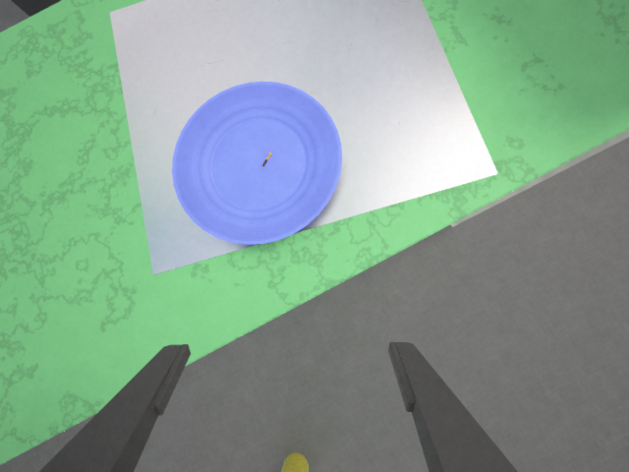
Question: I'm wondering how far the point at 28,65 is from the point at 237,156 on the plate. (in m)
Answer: 0.353

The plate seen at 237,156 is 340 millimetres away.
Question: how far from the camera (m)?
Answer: 0.34

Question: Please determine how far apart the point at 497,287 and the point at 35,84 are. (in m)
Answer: 1.303

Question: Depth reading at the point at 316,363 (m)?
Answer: 1.034

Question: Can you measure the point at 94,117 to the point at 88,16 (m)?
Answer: 0.166

